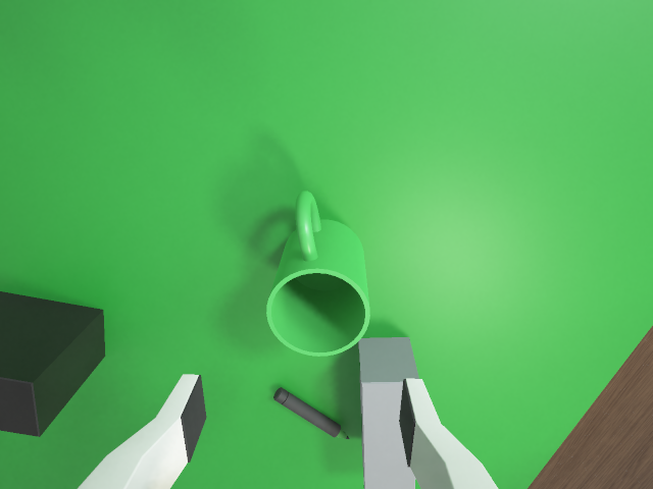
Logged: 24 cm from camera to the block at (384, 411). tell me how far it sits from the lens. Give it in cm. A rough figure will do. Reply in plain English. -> It's 24 cm away.
